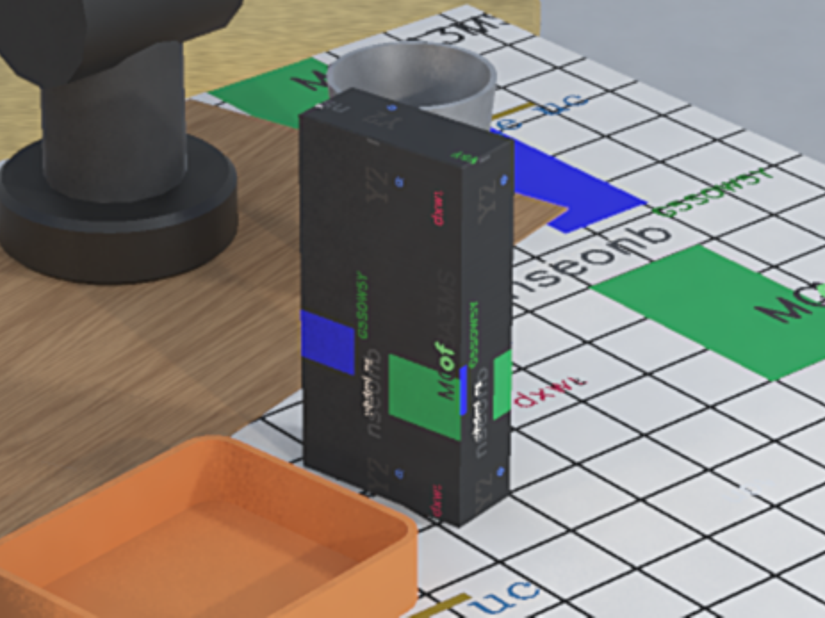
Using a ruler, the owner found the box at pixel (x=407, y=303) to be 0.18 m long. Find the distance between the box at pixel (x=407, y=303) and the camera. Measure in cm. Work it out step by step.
Real span: about 18.0 cm (as stated)
Opposite edges: (406, 104), (406, 506)
Span in the image = 506 - 104 = 402 px
Focal length: about 3860 px
Distance from the camera = focal length * real span / span in the image = 3860 * 18.0 / 402 = 172.8 cm
